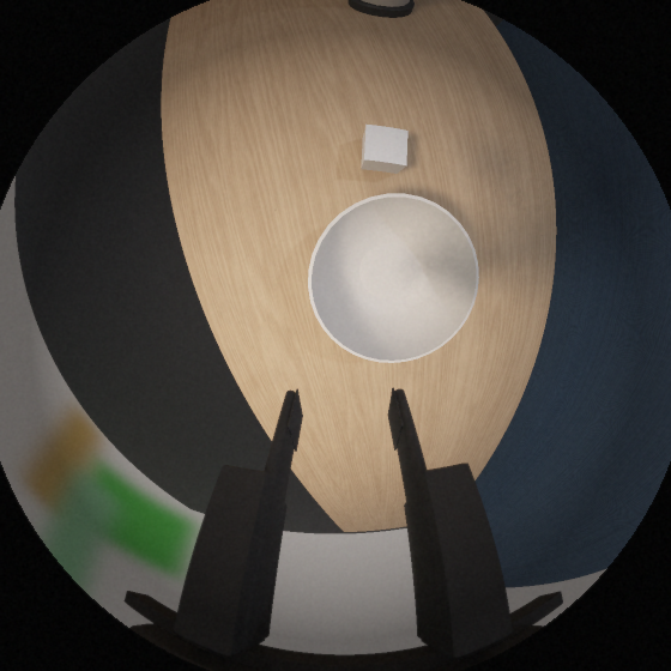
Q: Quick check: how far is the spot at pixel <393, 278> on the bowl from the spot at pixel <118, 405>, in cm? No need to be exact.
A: Approximately 277 centimetres.
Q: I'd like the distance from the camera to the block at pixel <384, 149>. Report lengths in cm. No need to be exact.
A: About 15 centimetres from the camera.
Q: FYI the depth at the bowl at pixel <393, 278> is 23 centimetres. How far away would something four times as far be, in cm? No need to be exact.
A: That would be 92 centimetres.
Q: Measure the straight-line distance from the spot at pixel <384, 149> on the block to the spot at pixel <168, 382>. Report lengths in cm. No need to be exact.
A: 156 centimetres
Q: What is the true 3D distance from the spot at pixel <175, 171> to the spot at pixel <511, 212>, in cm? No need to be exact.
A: 41 centimetres
